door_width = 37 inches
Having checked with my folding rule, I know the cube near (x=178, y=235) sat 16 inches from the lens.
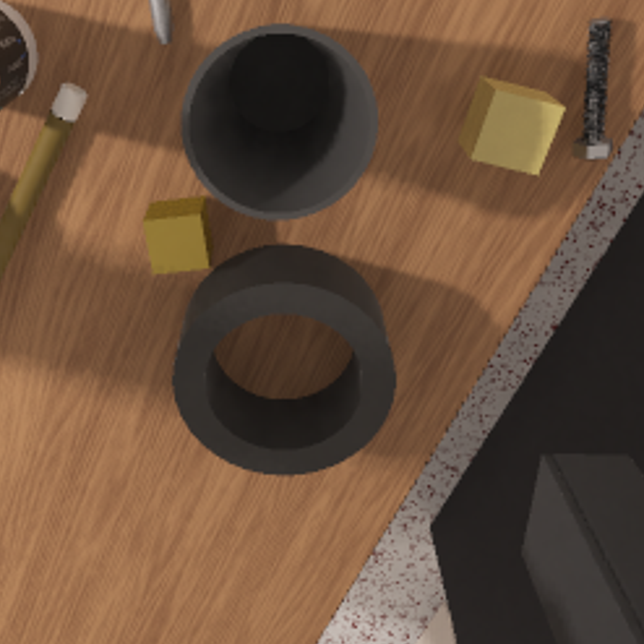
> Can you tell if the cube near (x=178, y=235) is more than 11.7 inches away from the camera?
Yes
